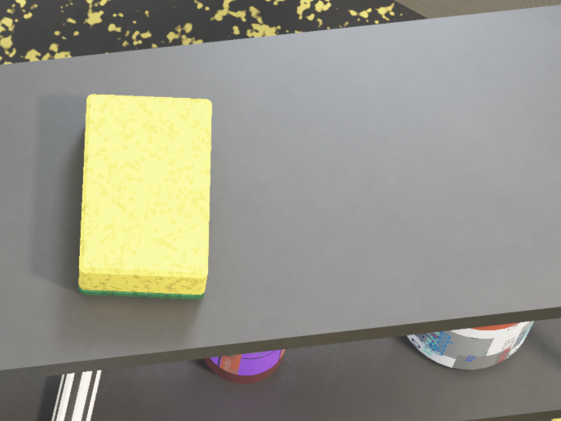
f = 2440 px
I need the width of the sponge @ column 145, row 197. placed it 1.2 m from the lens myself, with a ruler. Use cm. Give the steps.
Depth ≈ 120.0 cm (as stated)
Endpoints: (82, 194), (209, 199)
Span in pixels = √((209 - 82)² + (199 - 194)²) = 127 px
Actual span = depth · span in pixels / focal length = 120.0 · 127 / 2440 = 6.2 cm
